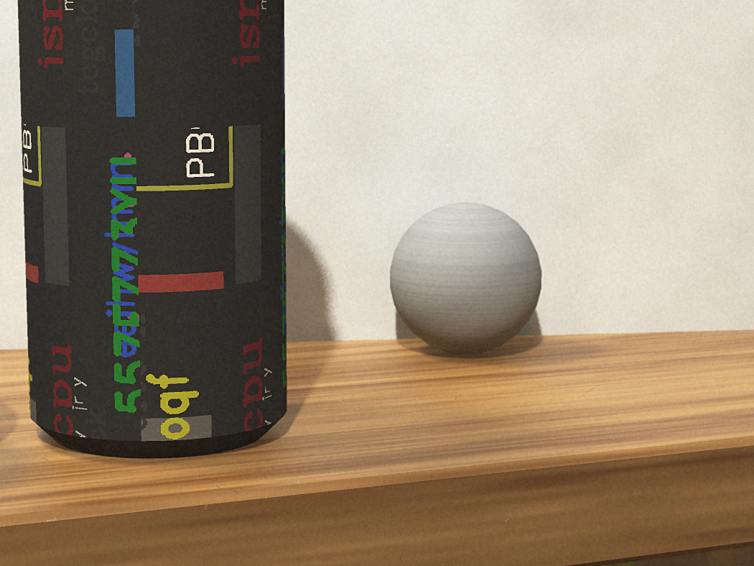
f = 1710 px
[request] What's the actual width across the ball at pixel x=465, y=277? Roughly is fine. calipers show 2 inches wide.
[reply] 2 inches.
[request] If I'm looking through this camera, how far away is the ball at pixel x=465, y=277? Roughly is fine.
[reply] 22 inches.
